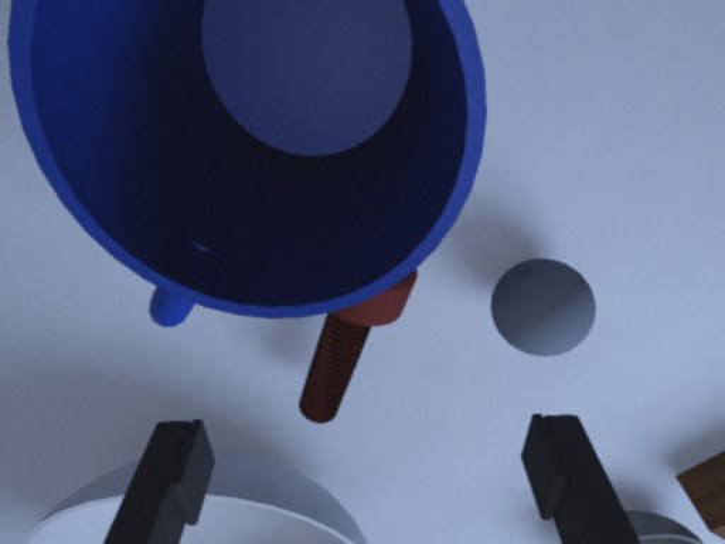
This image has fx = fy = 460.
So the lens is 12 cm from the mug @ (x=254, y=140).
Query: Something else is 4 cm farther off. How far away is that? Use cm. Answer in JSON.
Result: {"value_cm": 16}
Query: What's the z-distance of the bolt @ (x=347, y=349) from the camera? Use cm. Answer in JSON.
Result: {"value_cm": 14.1}
